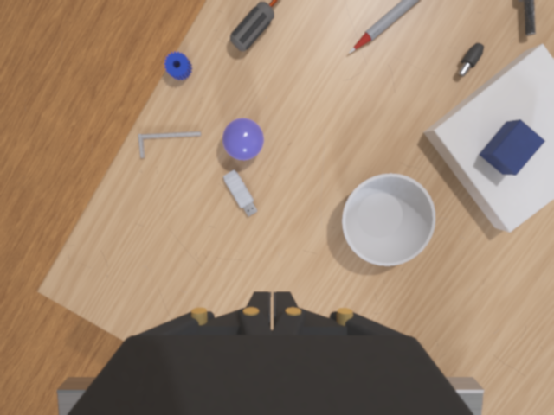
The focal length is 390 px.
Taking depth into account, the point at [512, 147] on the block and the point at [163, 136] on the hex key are 35 cm apart.
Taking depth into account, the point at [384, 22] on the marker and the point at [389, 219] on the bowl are 20.5 cm apart.
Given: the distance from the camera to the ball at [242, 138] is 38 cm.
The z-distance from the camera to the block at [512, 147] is 37.4 cm.
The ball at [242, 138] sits 38 cm from the camera.
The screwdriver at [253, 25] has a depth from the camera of 38.6 cm.
